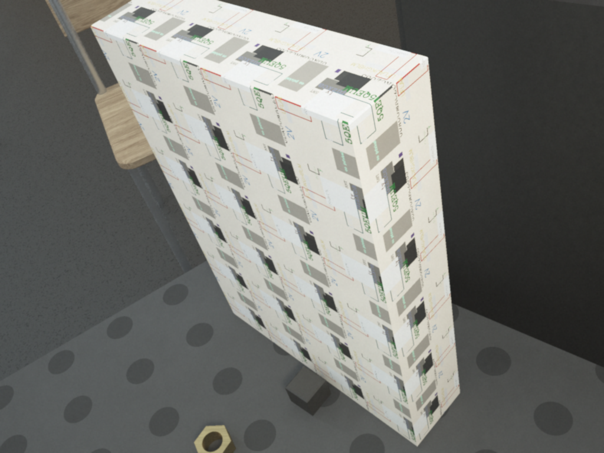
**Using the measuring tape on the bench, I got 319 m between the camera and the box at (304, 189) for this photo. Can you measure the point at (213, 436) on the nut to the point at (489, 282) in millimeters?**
243mm

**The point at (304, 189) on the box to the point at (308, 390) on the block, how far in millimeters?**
217mm

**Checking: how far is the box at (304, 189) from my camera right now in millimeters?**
That 319 m doesn't fit this picture. I'd estimate 319mm.

